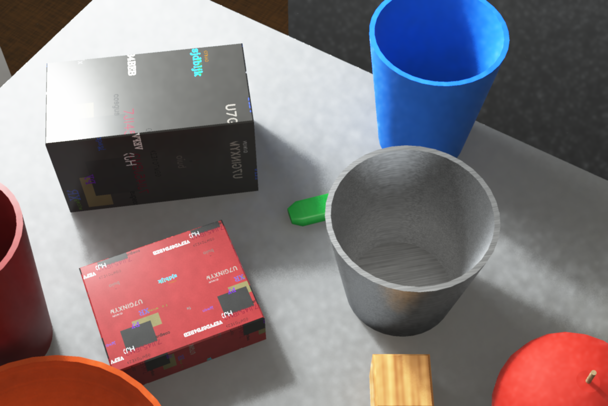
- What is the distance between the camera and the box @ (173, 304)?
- About 0.514 meters
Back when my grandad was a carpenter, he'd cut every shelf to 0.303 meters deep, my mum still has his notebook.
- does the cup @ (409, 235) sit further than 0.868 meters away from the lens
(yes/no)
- No
